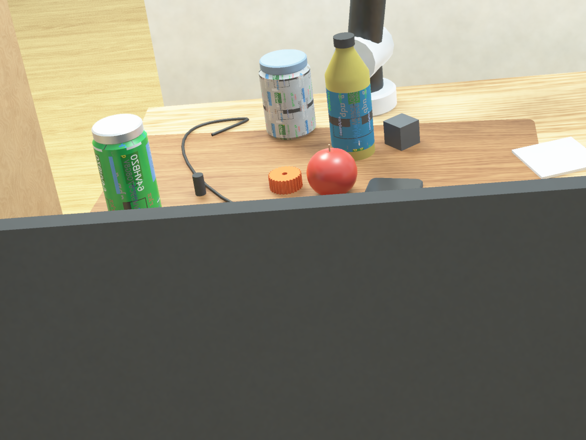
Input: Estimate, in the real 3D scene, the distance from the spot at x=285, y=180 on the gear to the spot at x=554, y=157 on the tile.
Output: Roughly 37.7 centimeters in a straight line.
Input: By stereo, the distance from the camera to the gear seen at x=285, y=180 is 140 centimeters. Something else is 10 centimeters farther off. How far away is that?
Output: That would be 150 centimeters.
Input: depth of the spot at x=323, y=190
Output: 135.9 centimeters.
